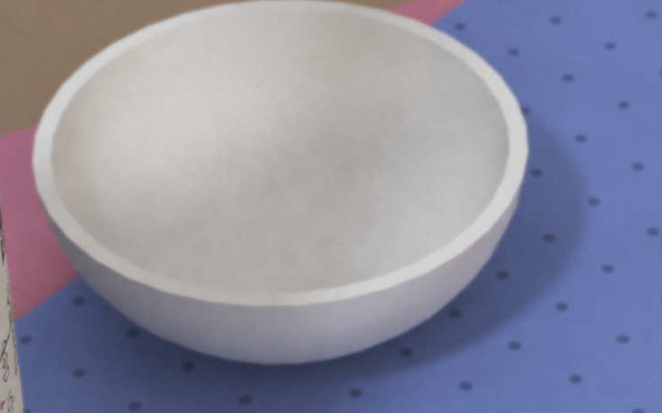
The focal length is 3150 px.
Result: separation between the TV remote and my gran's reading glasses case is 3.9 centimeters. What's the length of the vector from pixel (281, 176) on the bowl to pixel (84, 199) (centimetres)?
4.1
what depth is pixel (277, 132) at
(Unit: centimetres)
56.8
